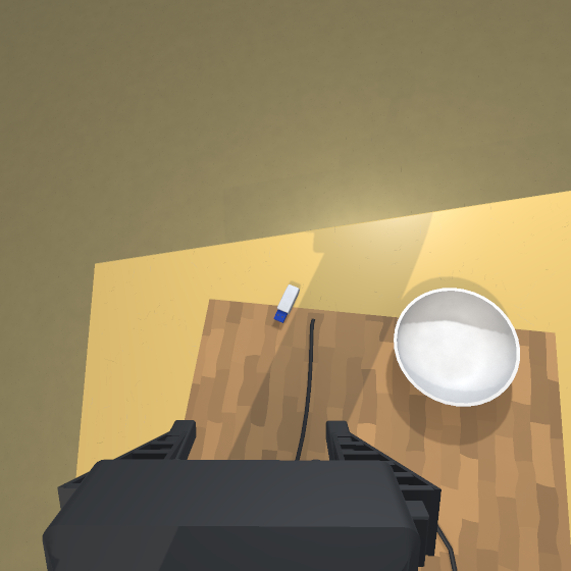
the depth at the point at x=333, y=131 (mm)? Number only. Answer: 1517
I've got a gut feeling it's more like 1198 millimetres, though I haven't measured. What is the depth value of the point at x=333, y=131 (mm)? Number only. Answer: 1517
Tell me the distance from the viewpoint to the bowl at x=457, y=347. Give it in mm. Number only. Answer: 374
